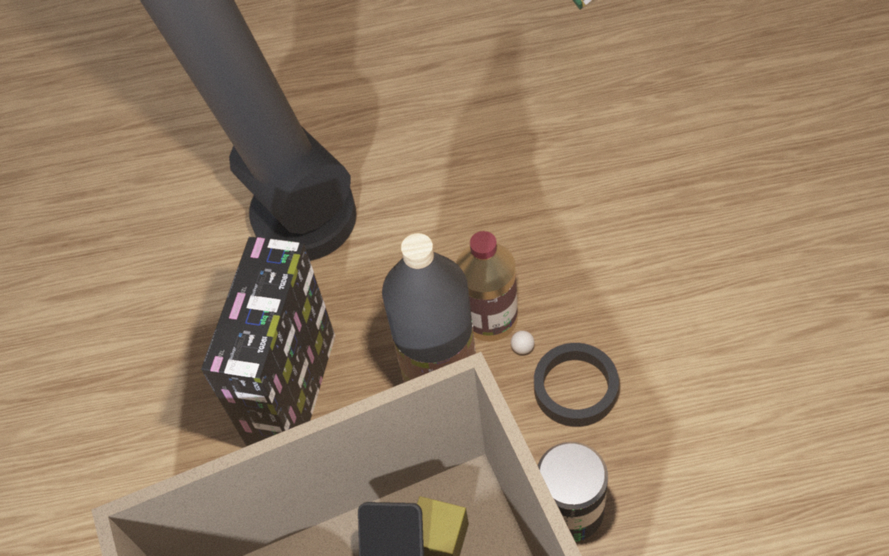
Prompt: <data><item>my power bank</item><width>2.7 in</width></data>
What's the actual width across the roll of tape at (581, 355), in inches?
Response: 3.8

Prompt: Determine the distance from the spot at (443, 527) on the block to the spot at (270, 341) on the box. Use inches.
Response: 10.6

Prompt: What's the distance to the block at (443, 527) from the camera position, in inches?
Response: 45.5

